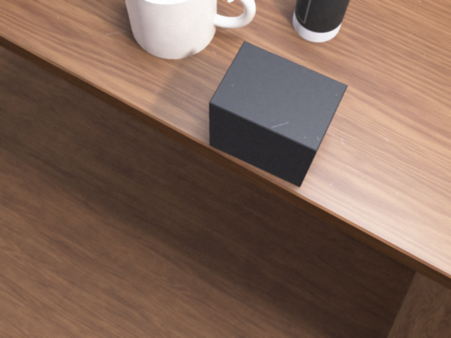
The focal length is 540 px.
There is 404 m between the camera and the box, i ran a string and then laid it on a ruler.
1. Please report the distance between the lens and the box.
I think there's been a mix-up: it looks like 404 mm, not 404 m.
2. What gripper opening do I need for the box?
approx. 87 mm
